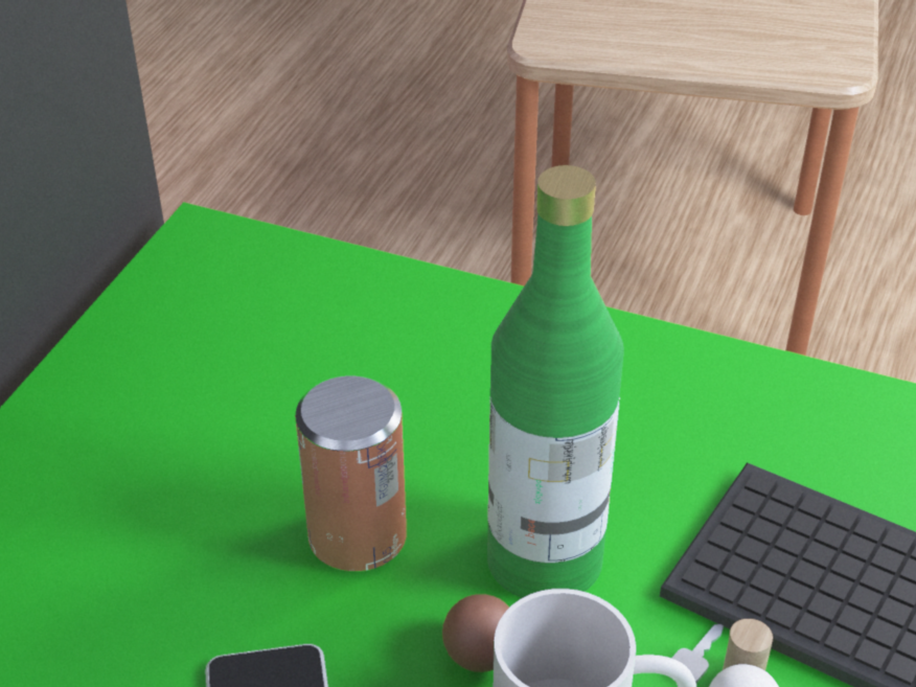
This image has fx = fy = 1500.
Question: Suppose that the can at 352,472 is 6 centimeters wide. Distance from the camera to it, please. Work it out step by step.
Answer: Physical size = 6.0 cm (your figure)
Edge pixels: (302, 478), (403, 469)
Apparent size = √((403 − 302)² + (478 − 469)²) = 101 px
Depth = focal length × physical size ÷ apparent size = 1500 × 6.0 ÷ 101 = 89.1 cm
